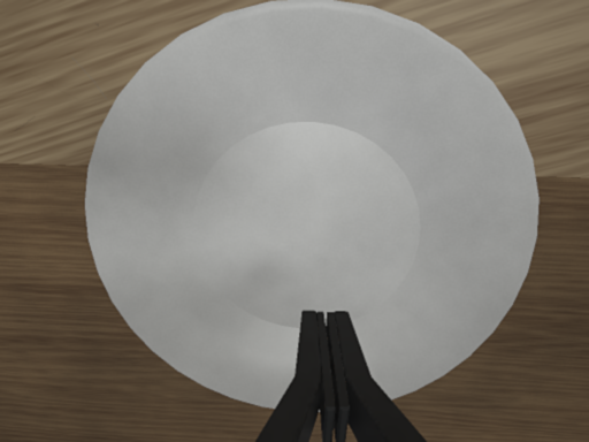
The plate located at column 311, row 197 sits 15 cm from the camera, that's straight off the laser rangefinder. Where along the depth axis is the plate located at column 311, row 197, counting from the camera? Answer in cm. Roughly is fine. It's 15 cm, as stated.
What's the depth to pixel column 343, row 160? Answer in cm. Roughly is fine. The camera is 14 cm from pixel column 343, row 160.
